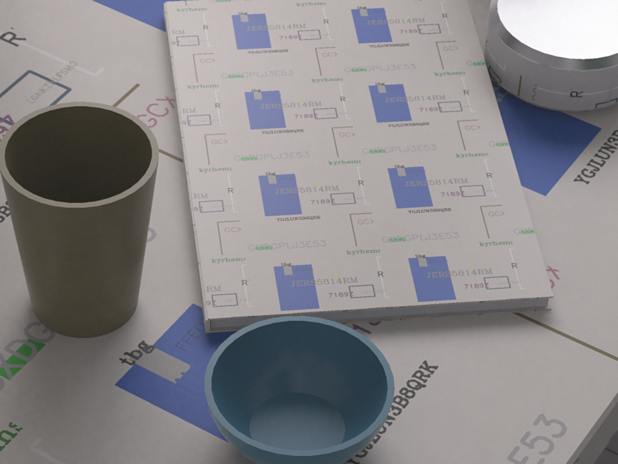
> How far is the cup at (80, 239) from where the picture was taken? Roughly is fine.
~97 cm.
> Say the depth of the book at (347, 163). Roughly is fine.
~110 cm.
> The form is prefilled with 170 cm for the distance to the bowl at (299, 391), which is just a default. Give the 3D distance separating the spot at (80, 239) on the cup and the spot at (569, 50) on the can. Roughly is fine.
~30 cm.
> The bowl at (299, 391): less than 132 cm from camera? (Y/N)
Y.
